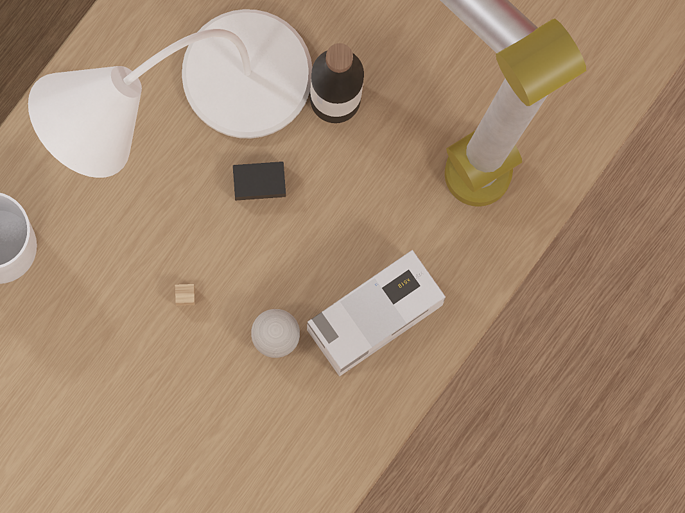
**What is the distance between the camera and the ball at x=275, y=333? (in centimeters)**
378 cm

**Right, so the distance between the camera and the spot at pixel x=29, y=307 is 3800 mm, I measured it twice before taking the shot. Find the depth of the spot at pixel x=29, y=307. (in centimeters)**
380 cm

